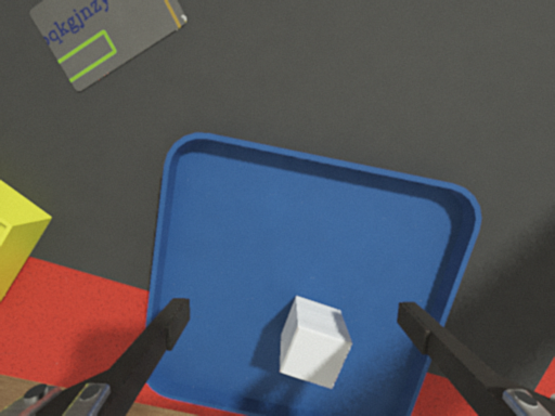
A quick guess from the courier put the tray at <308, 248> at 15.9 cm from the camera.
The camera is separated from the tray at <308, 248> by 15.8 cm.
